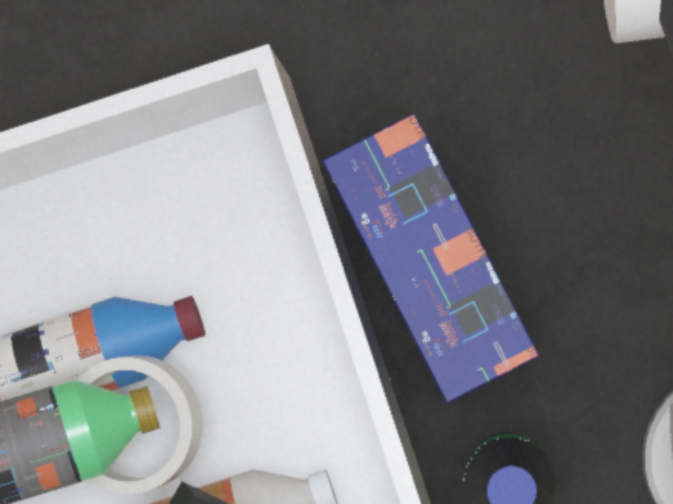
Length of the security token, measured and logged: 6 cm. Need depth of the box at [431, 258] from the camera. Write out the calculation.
Real span ≈ 16.8 cm
Opposite edges: (368, 136), (493, 379)
Span in the image = √((493 − 368)² + (379 − 136)²) = 273 px
Focal length ≈ 2360 px
Distance = focal length × real span ÷ span in the image = 2360 × 16.8 ÷ 273 = 145.2 cm
